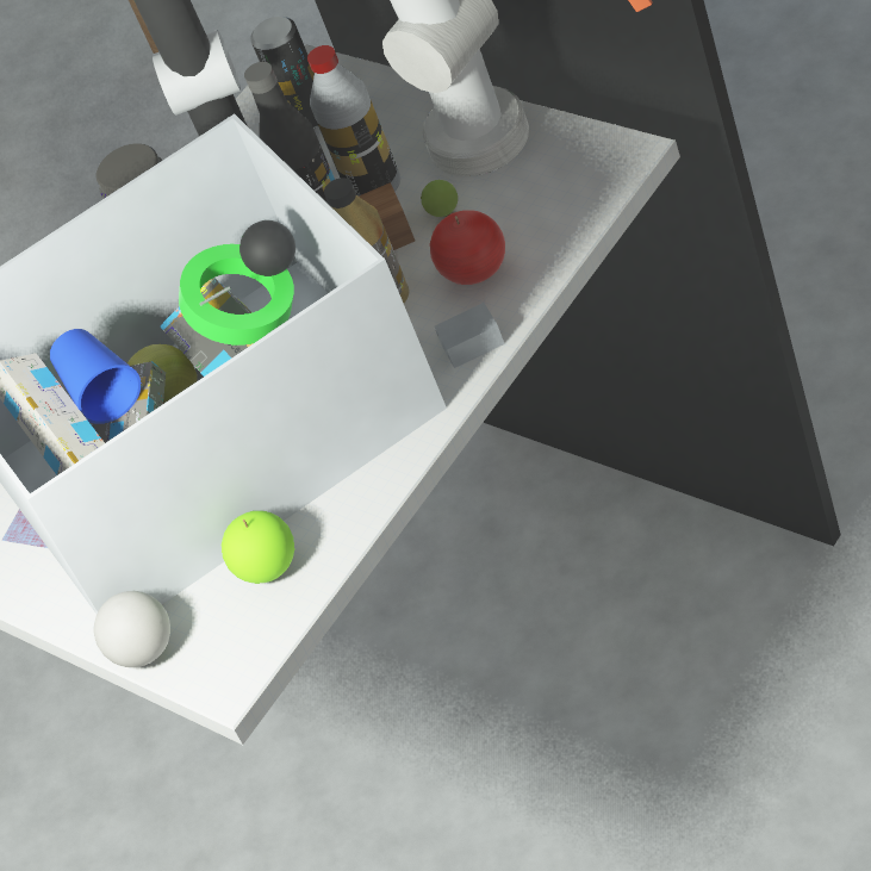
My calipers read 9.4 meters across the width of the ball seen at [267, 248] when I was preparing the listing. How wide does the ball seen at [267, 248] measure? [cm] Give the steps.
9.4 meters can't be right, so I'll go by the picture.
Distance from the camera ≈ 251.3 cm
Opposite edges: (240, 248), (294, 248)
Apparent span = 294 − 240 = 54 px
Focal length ≈ 2520 px
True span = distance from the camera × apparent span / focal length = 251.3 × 54 / 2520 = 5.4 cm
